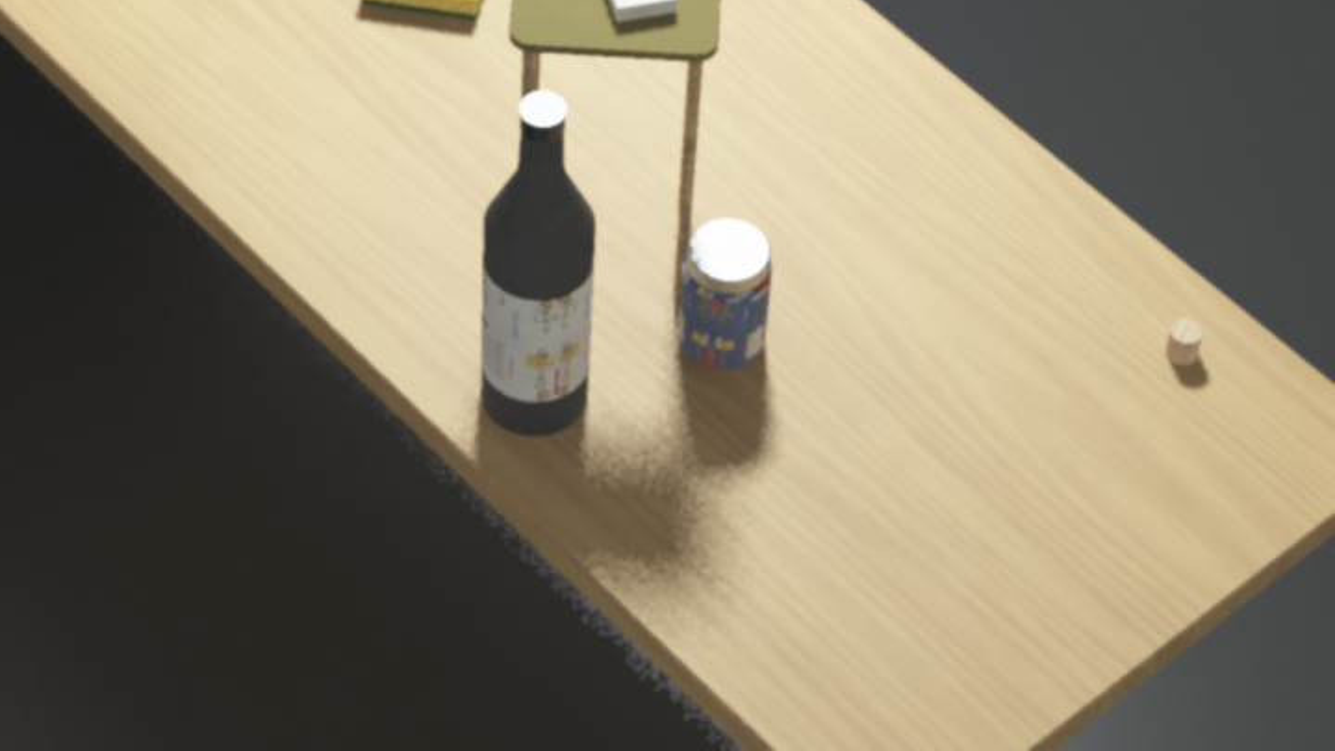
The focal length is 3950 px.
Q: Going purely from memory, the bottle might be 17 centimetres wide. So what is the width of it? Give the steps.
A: Depth ≈ 264.7 cm
Edges: (482, 263), (593, 265)
Size in the image = √((593 − 482)² + (265 − 263)²) = 111 px
Real size = depth × size in the image / focal length = 264.7 × 111 / 3950 = 7.4 cm
